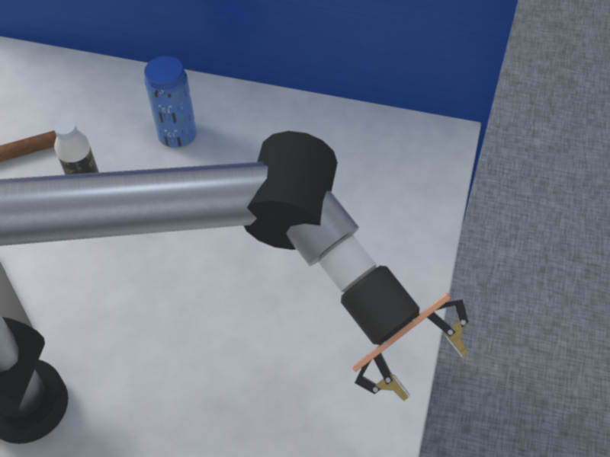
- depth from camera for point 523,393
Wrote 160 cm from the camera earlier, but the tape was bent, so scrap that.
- approximately 200.4 cm
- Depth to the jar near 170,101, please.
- approximately 121.9 cm
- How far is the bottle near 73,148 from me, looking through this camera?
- approximately 118.6 cm
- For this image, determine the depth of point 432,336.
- approximately 111.4 cm
